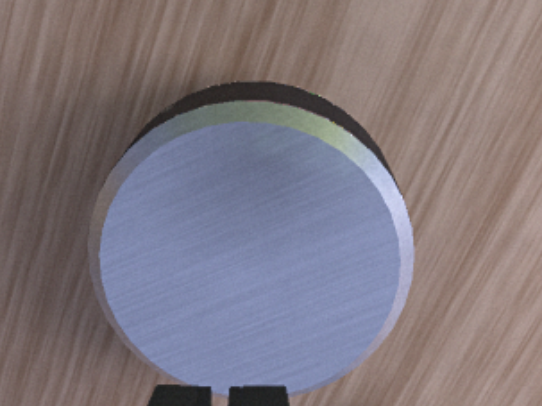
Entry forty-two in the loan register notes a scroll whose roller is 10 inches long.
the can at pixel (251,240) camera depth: 7.5 inches
